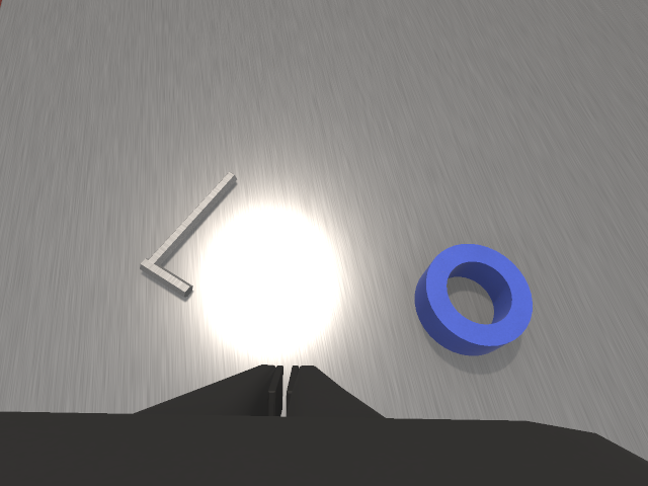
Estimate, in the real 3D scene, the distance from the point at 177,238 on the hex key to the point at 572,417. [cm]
20.8 cm
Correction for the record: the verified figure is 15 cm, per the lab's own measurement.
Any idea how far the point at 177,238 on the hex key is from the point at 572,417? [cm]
15 cm
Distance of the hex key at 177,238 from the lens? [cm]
15.4 cm
